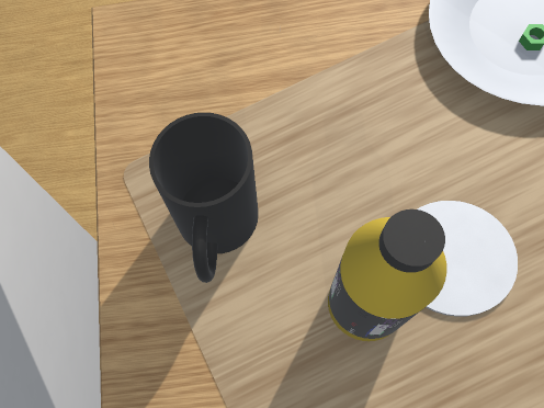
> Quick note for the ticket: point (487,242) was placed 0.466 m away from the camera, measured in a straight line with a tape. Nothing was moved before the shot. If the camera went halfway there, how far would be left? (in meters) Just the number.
0.233
